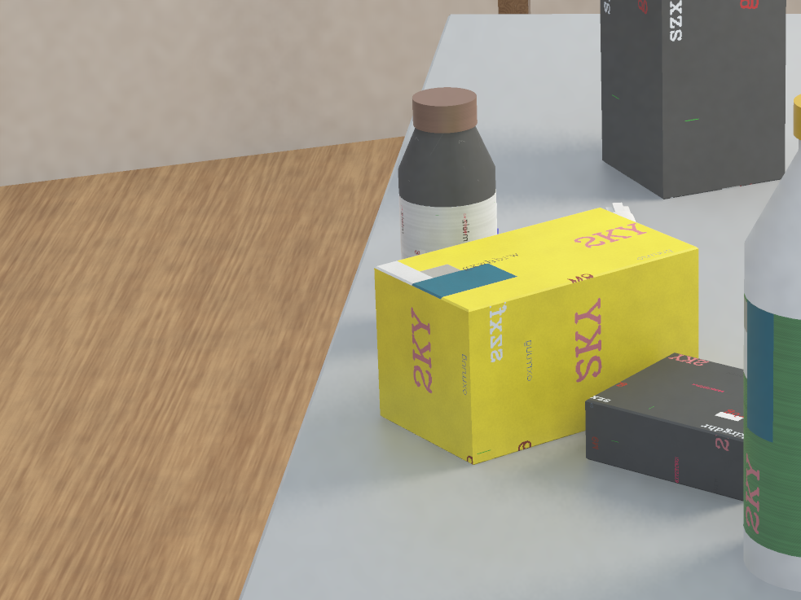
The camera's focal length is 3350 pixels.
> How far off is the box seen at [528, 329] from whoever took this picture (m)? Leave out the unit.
1.44
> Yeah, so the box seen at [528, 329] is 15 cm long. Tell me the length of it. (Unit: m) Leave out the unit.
0.15
